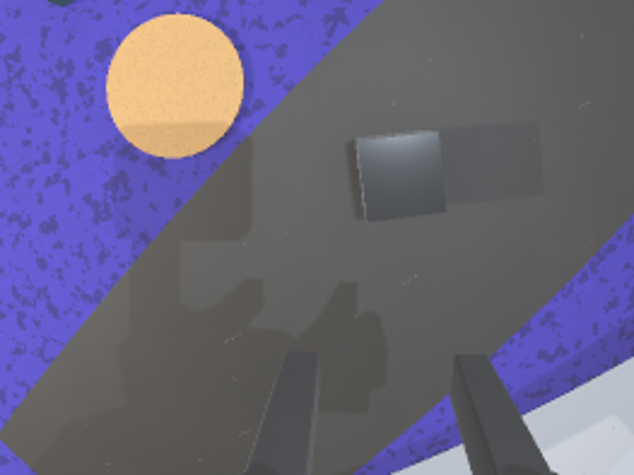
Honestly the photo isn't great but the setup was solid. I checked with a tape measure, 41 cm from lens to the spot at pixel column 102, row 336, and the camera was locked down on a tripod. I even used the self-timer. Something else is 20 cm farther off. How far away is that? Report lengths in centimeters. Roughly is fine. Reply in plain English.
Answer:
Going by the figure you gave, it's 61 cm.
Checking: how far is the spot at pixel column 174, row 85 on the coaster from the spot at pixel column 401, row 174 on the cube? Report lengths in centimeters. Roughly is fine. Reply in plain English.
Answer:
Straight line: 17 cm.
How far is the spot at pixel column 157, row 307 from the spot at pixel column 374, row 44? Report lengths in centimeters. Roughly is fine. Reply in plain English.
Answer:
I get 24 cm.
